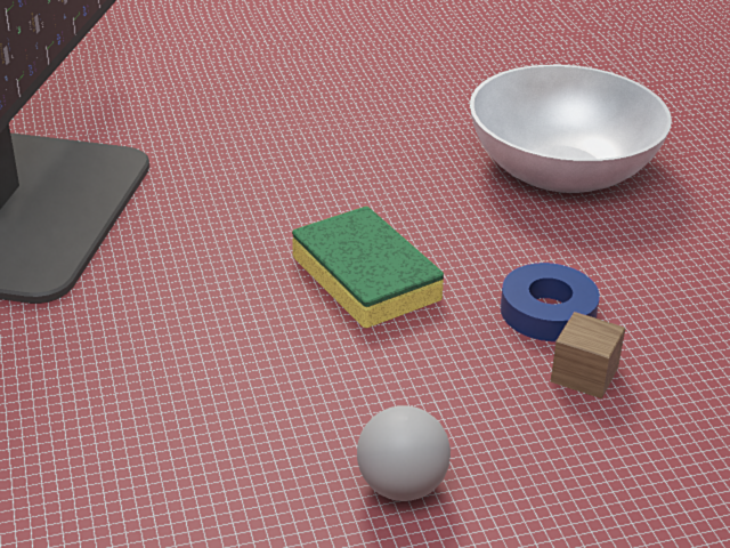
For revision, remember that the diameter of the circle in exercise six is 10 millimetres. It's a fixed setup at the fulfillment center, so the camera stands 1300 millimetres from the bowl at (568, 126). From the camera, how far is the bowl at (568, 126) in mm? 1300 millimetres.
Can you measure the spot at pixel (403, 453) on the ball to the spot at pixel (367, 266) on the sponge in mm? Approximately 257 millimetres.
